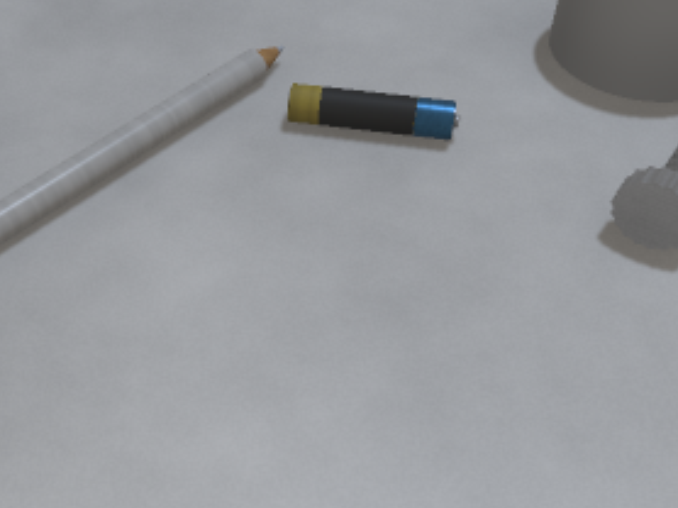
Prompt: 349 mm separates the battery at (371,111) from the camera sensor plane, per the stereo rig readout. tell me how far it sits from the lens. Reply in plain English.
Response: Depth: 349 mm.

